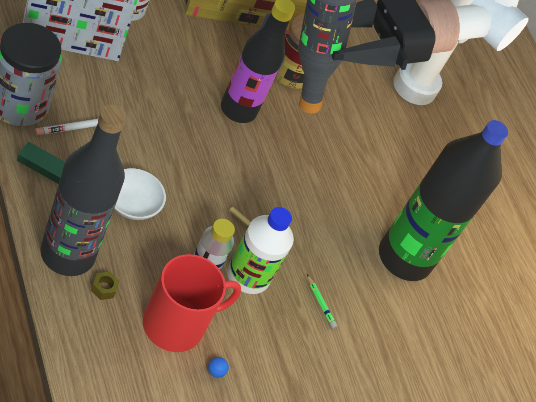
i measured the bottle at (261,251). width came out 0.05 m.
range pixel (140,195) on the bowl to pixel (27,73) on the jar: 0.19 m
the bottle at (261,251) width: 0.05 m
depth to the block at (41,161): 1.37 m
